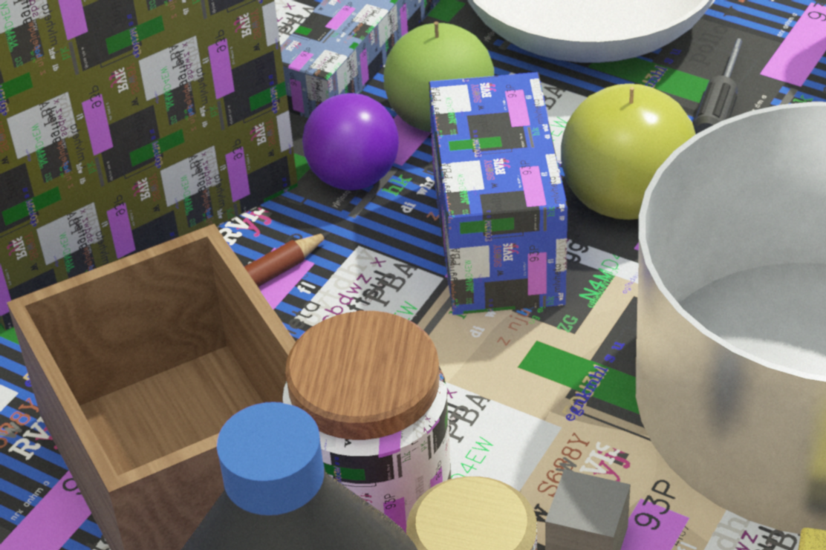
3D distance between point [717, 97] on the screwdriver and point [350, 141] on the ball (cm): 23
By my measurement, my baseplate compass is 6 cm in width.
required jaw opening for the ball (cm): 6
